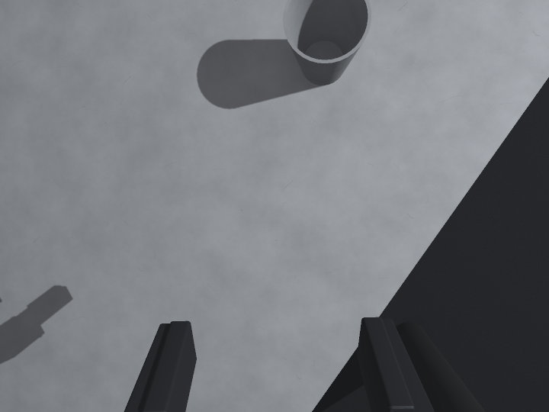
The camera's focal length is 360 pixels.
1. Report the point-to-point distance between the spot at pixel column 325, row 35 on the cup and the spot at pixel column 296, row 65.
About 0.046 meters
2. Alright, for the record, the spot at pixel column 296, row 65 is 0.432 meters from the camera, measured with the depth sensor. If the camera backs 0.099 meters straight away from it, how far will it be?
0.531 meters
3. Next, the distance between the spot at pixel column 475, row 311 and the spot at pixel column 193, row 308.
About 0.883 meters
